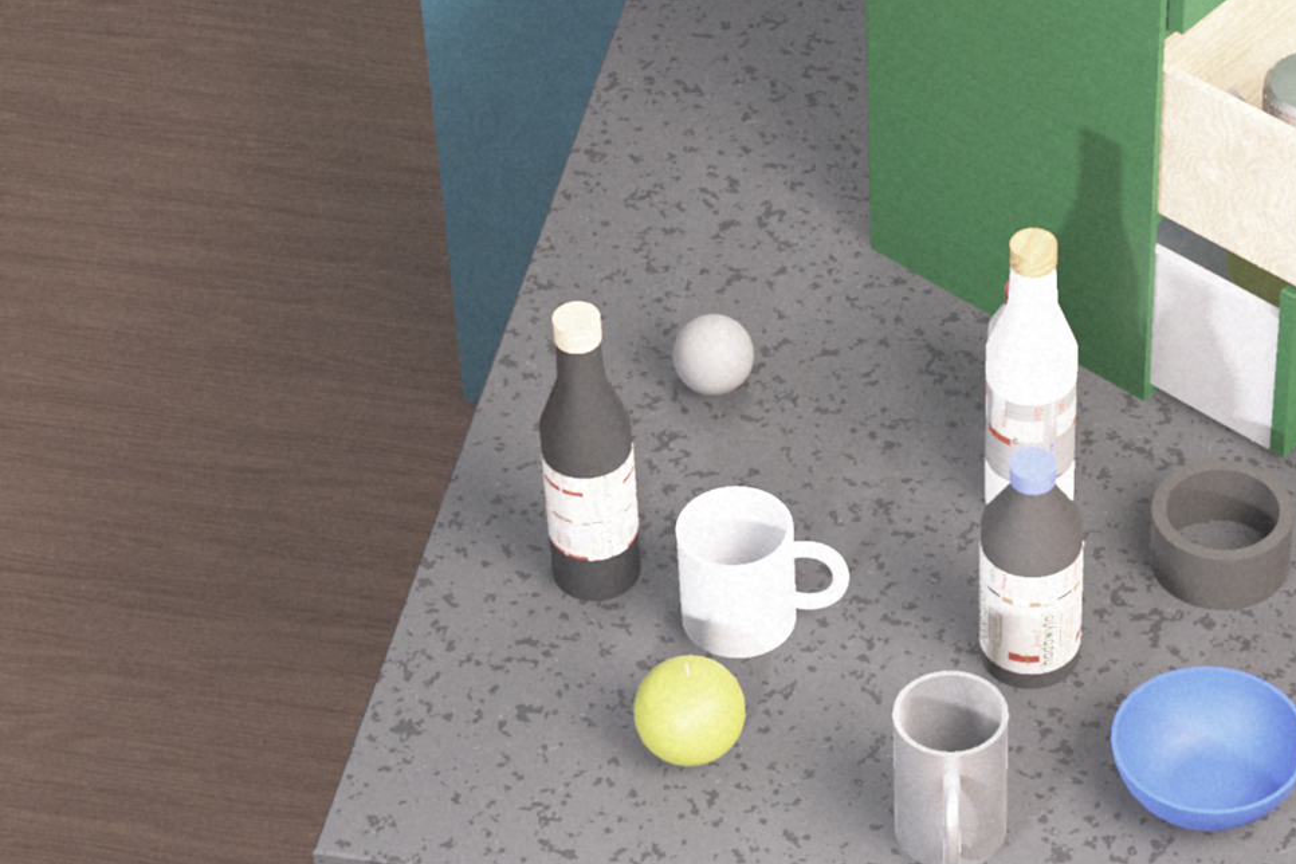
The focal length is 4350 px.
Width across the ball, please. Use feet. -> Probably around 0.2 ft.
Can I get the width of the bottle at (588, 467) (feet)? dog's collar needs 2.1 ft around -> It measures about 0.2 ft.
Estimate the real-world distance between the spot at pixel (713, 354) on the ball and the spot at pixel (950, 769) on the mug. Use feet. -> My estimate is 1.5 ft.
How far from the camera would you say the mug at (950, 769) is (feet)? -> It's 8.8 ft away.
